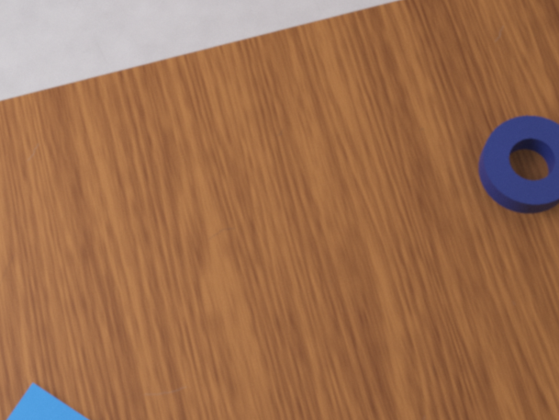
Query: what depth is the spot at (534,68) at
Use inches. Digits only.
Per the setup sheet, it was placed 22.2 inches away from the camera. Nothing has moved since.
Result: 22.2
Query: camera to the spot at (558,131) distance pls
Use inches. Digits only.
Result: 21
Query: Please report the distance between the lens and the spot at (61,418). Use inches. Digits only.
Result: 19.5
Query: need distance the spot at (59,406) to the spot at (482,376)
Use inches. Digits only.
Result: 9
